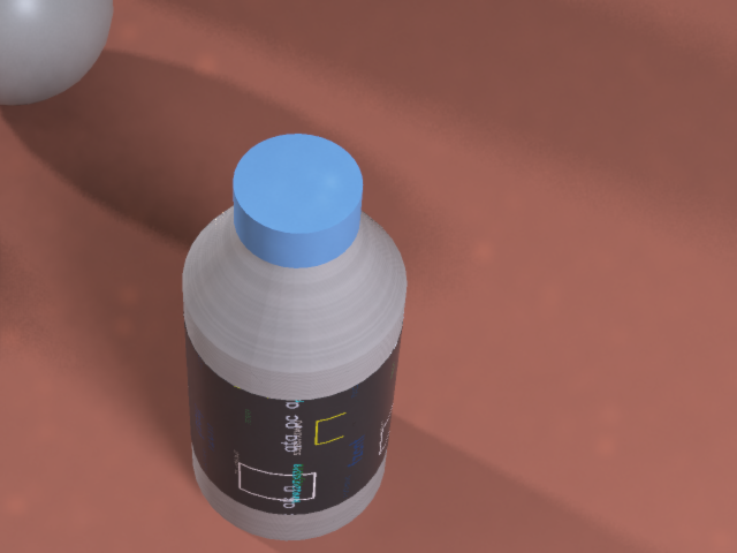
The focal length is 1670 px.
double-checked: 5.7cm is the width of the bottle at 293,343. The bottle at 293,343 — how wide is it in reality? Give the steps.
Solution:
Physical span = 5.7 cm (from the question)
So the width is 5.7 cm.
